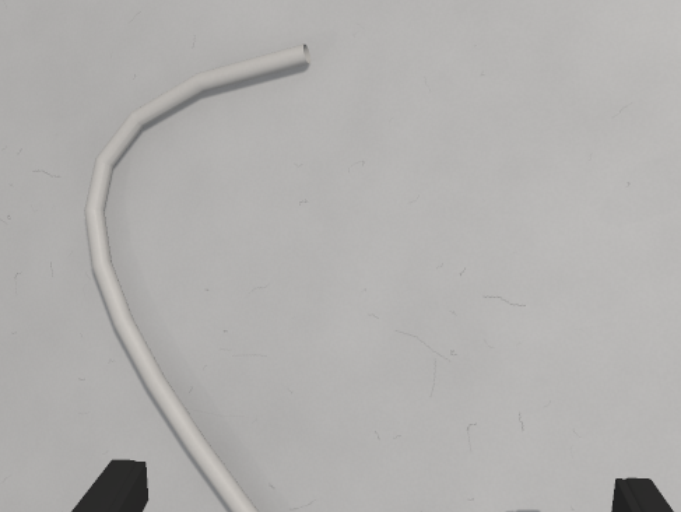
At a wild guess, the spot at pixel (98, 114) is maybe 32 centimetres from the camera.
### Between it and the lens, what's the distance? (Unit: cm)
24.5 centimetres

